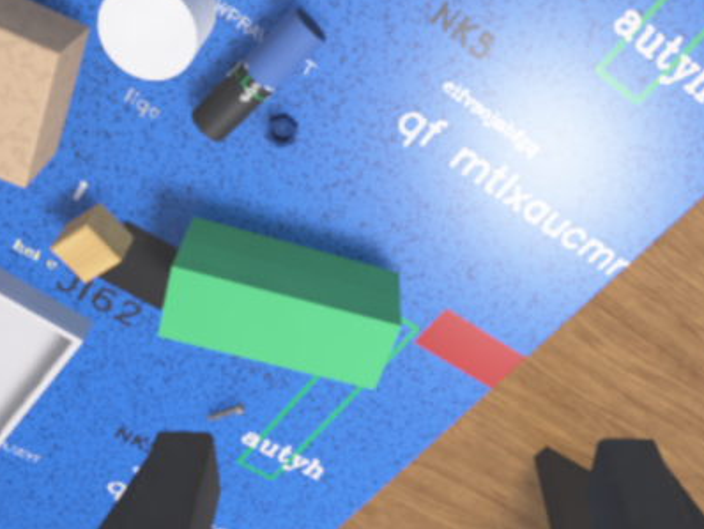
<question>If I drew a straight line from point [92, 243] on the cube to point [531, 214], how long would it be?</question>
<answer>206 millimetres</answer>
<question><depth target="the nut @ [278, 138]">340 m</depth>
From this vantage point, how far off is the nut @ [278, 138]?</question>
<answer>340 m can't be right. It looks like about 336 millimetres.</answer>
